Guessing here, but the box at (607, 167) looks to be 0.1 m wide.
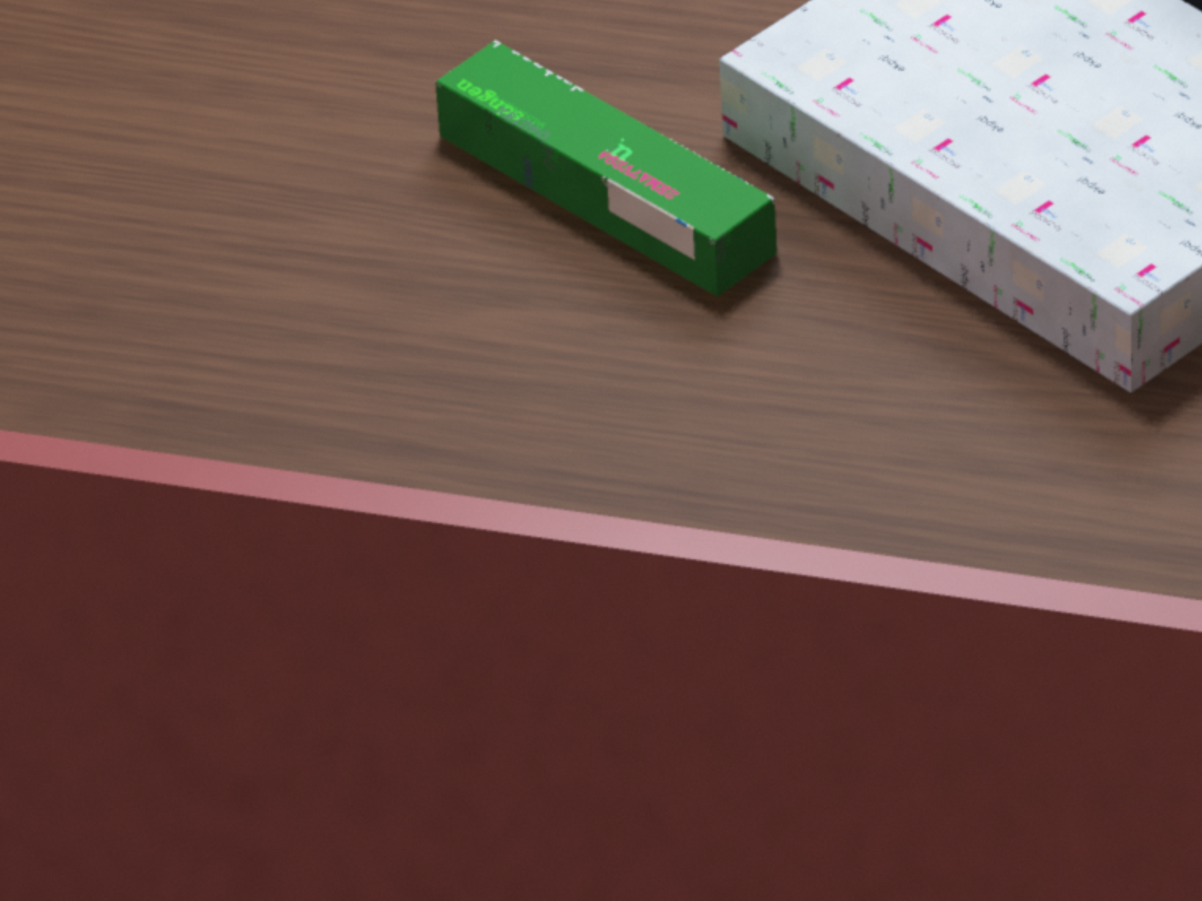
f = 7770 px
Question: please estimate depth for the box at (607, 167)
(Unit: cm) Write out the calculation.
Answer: Physical span ≈ 5.6 cm
Edges: (578, 215), (633, 118)
Apparent span = √((633 - 578)² + (215 - 118)²) = 112 px
Distance = focal length × physical span / apparent span = 7770 × 5.6 / 112 = 388.5 cm
